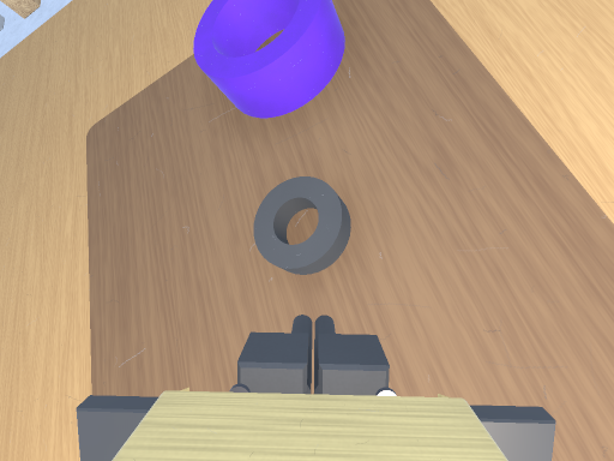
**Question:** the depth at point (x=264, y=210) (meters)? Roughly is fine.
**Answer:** about 0.23 m

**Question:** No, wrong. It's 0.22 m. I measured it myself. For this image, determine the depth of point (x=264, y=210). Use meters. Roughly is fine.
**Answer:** 0.22 m

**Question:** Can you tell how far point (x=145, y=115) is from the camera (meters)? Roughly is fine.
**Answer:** about 0.34 m

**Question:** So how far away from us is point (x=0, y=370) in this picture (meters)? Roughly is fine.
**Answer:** about 0.31 m

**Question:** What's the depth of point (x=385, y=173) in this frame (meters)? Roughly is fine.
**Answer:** about 0.21 m

